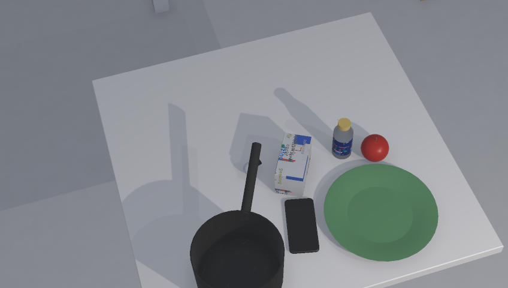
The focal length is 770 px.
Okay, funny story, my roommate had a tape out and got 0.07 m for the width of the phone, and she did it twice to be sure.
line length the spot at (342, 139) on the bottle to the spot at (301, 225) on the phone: 0.24 m
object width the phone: 0.07 m
